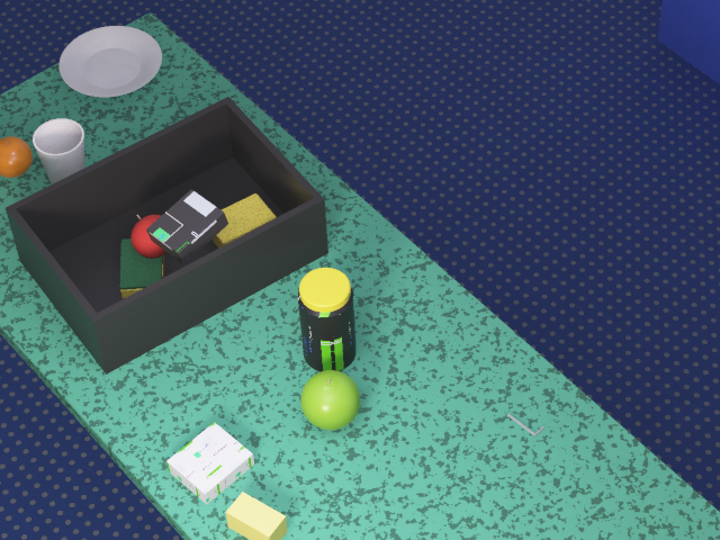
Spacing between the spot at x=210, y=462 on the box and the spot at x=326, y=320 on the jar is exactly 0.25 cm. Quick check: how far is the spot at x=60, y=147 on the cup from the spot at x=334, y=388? approx. 0.66 metres
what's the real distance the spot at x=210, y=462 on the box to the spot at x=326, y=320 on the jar 0.25 cm can't be right. It looks like about 0.25 metres.
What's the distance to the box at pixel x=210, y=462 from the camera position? approx. 2.42 metres
